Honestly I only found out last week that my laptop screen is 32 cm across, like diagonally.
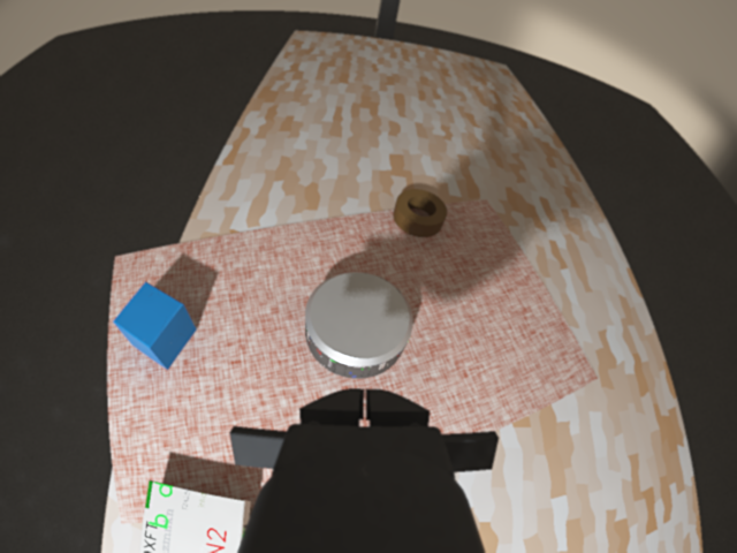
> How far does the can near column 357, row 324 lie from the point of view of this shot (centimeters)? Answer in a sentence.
I'd say 27.6 cm.
